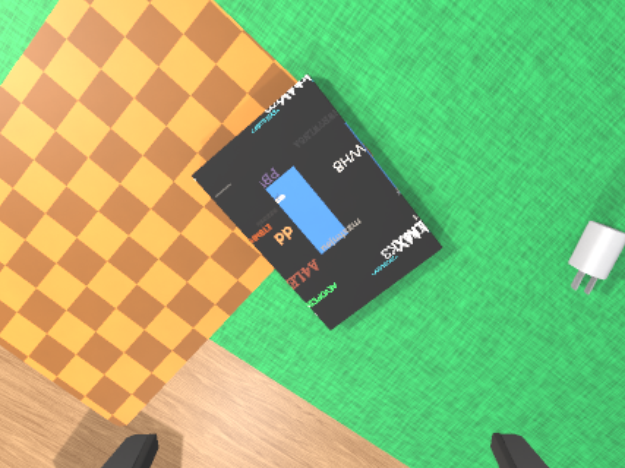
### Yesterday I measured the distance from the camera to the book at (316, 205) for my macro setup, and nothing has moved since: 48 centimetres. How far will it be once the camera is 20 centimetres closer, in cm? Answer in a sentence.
It works out to 28 centimetres.

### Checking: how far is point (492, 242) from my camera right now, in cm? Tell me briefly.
51 centimetres from the camera.

